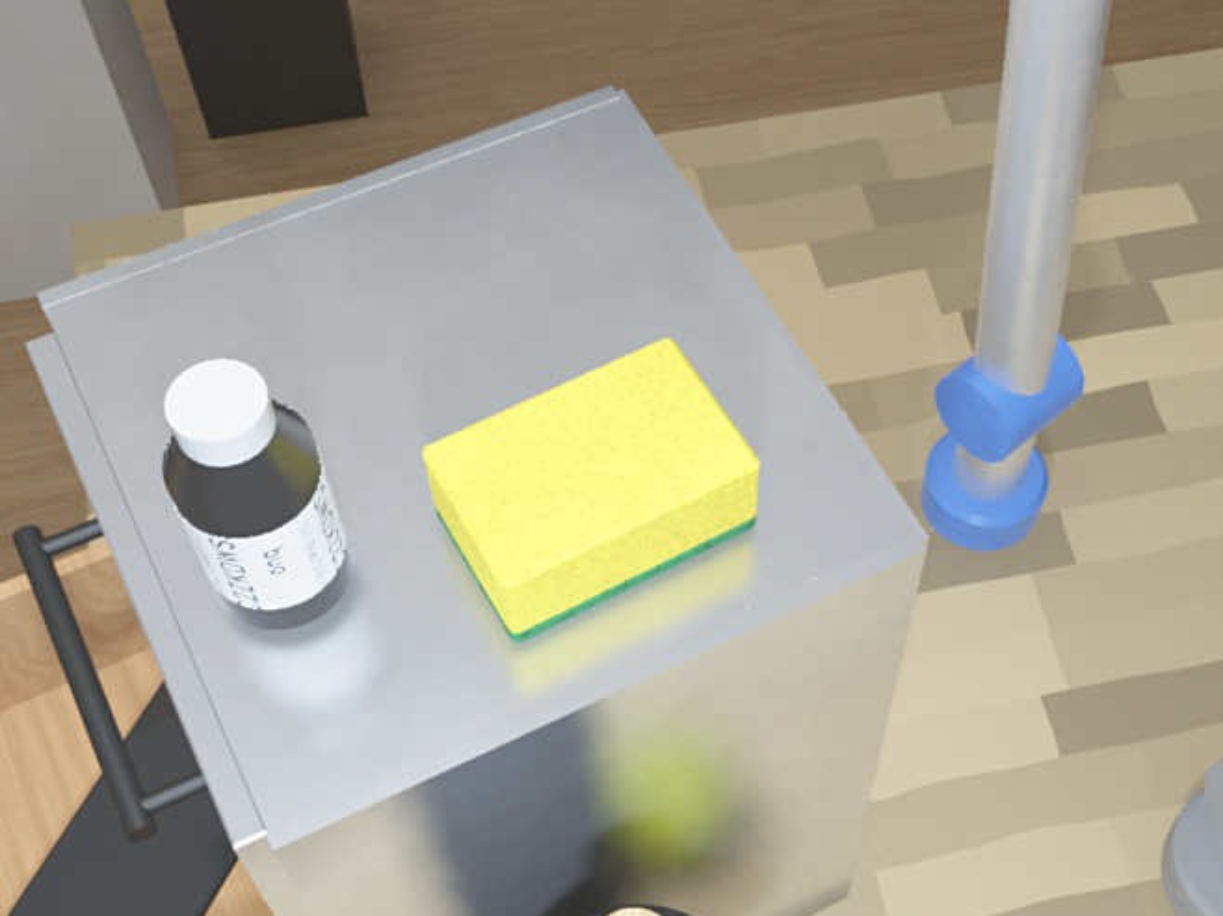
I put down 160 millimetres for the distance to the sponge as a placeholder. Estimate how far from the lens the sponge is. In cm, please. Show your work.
True span ~ 10.2 cm
Opposite edges: (459, 551), (729, 418)
Apparent span = sqrt((729 - 459)**2 + (551 - 418)**2) = 301 px
Focal length ~ 1750 px
Distance = focal length * true span / apparent span = 1750 * 10.2 / 301 = 59.3 cm
